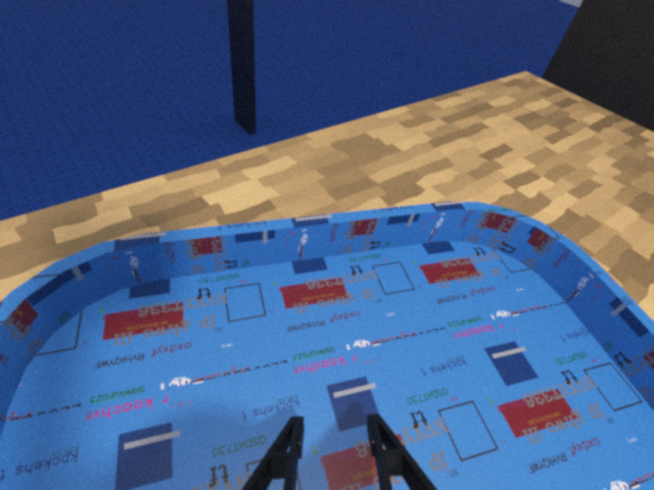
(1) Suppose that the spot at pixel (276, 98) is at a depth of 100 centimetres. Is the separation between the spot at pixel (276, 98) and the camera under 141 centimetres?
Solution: Yes.
